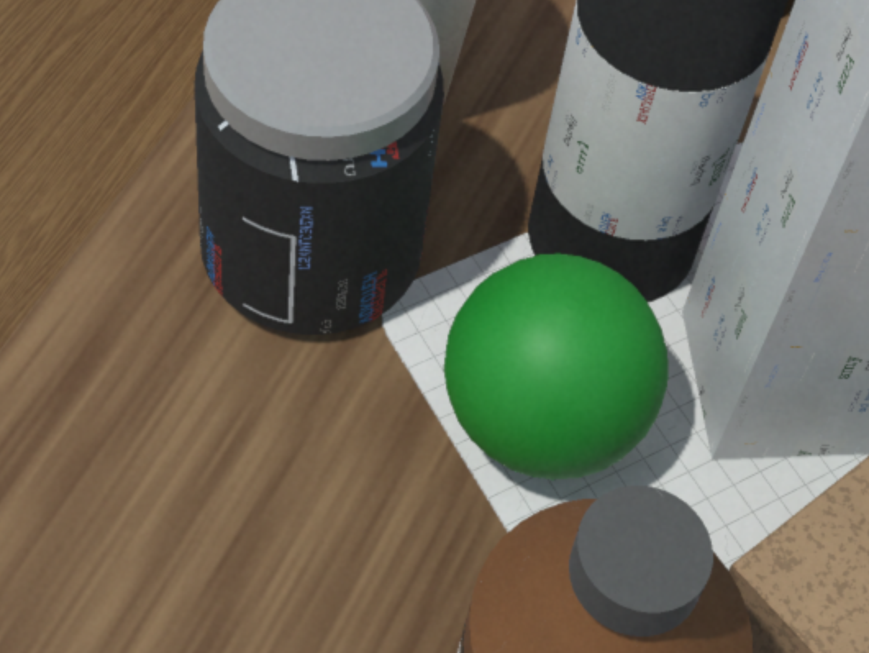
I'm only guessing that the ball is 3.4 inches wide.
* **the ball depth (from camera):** 19.9 inches
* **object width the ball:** 2.6 inches
